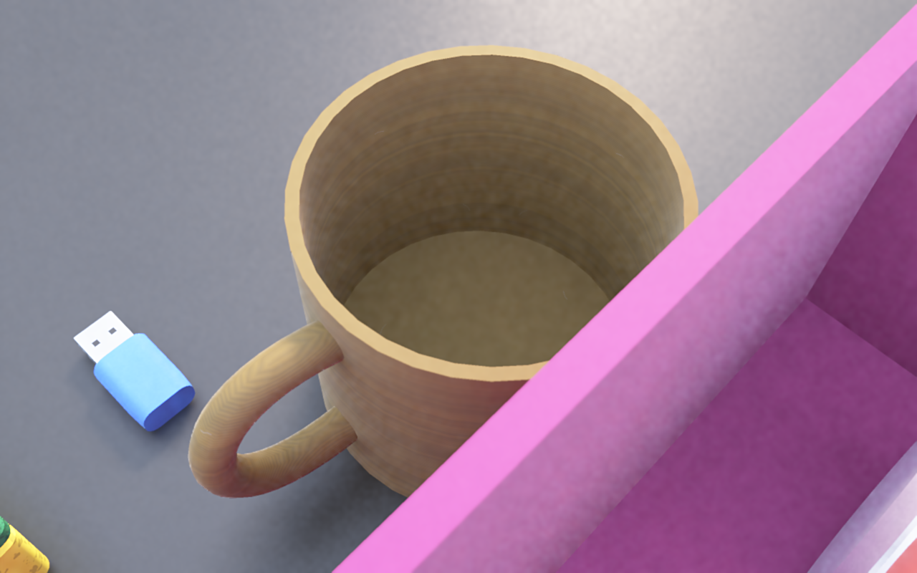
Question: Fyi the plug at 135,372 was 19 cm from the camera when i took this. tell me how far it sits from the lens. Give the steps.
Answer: Depth: about 19.0 cm (given)
No estimate is needed, so the answer is 19.0 cm.
